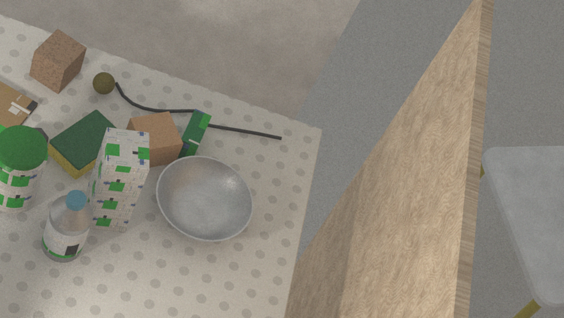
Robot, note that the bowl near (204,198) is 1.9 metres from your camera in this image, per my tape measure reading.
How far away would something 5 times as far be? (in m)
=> That would be 9.5 metres.
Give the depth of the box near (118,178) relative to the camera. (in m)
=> The depth is 1.68 metres.
